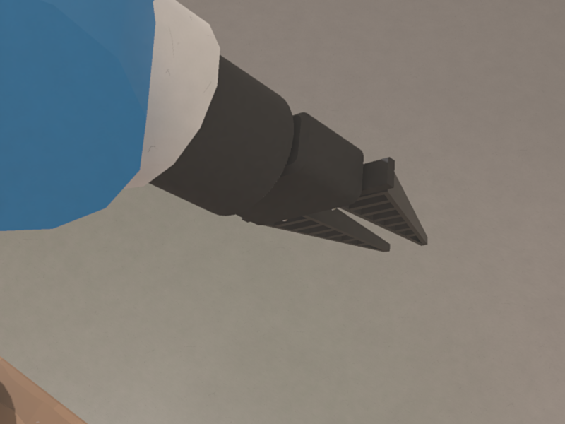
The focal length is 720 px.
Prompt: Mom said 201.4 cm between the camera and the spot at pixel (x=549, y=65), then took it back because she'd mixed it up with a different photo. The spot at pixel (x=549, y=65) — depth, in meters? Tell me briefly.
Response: Roughly 2.513m from the viewpoint.

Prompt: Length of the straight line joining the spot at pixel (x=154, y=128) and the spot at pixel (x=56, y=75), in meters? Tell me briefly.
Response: About 0.062m.

